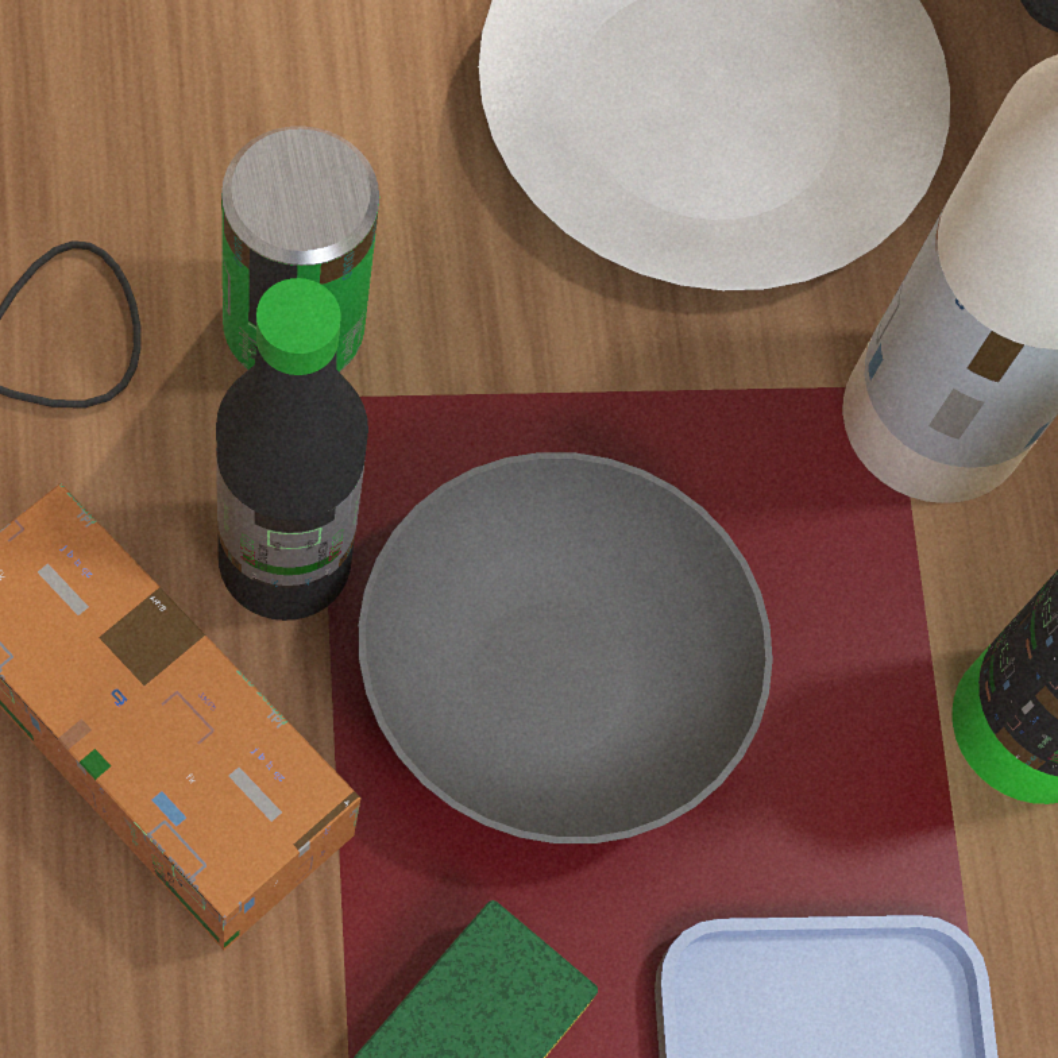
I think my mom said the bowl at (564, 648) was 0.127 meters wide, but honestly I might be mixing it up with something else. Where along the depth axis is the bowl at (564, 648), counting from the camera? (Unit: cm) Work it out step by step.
Actual size ≈ 17.6 cm
Edge pixels: (359, 647), (771, 647)
Size in pixels = 771 - 359 = 412 px
Focal length ≈ 2330 px
Distance from the camera = focal length · actual size / size in pixels = 2330 · 17.6 / 412 = 99.5 cm
